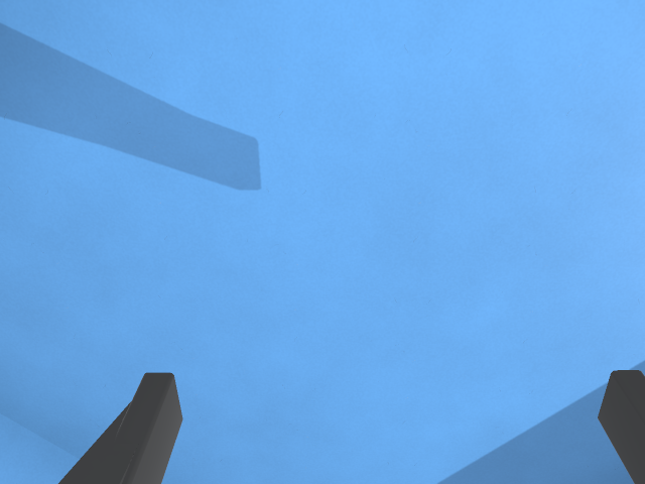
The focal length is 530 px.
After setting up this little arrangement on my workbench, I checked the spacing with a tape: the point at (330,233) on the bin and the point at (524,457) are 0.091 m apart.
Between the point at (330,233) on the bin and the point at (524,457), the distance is 0.091 m.
